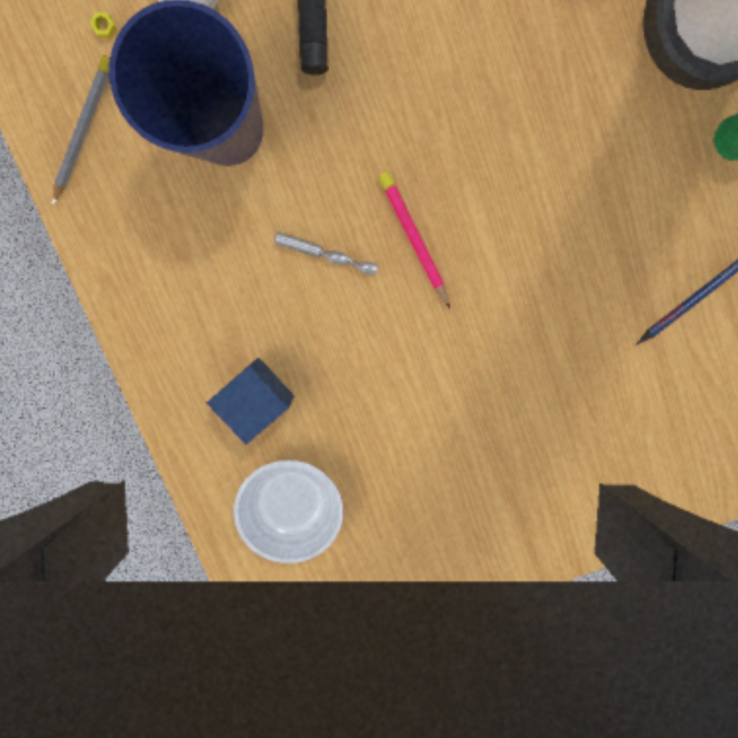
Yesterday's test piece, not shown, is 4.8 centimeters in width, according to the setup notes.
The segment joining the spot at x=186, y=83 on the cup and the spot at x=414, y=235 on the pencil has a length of 17 centimeters.
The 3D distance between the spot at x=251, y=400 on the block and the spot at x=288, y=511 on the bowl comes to 10 centimeters.
